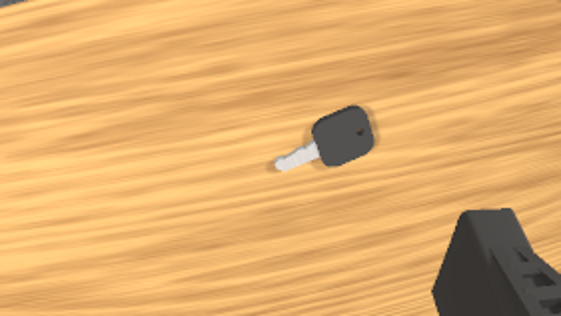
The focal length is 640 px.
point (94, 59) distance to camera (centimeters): 25
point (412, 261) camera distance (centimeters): 35
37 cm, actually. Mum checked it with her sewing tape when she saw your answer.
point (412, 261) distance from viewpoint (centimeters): 37
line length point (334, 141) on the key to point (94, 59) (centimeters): 12
